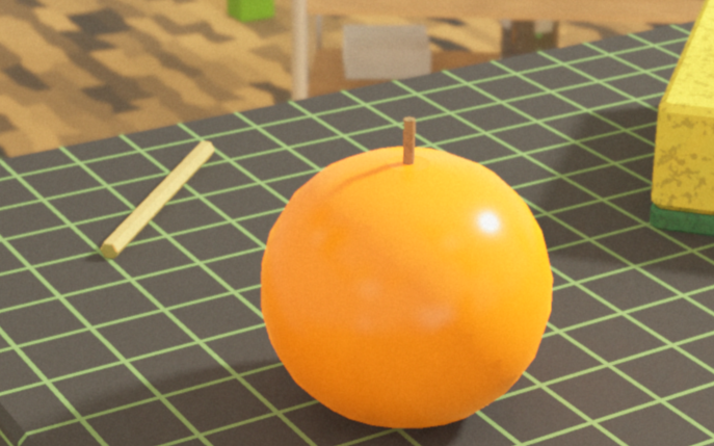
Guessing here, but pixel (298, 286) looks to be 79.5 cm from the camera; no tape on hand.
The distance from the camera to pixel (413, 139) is 40.7 cm.
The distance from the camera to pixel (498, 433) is 42.3 cm.
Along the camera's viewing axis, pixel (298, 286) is 40 cm out.
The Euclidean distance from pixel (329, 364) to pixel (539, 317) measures 4.7 cm.
